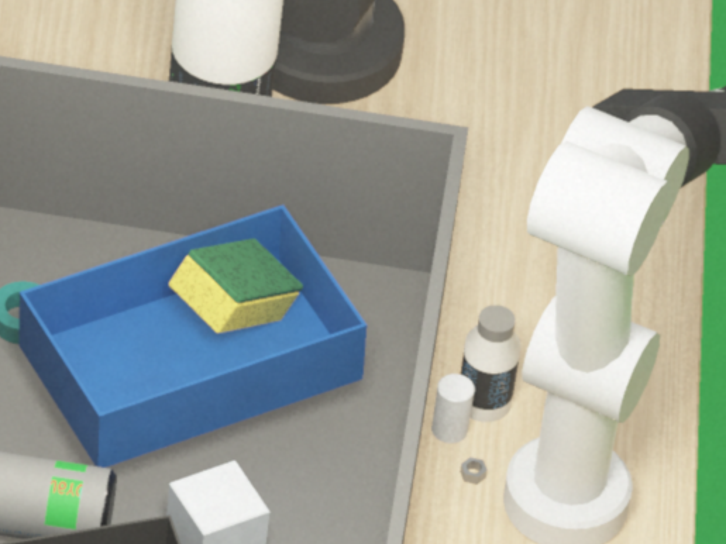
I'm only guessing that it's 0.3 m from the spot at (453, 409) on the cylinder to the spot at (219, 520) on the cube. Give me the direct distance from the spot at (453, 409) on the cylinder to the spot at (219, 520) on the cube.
The distance is about 0.24 m.

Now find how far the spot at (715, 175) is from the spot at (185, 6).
About 1.41 m, straight-line.

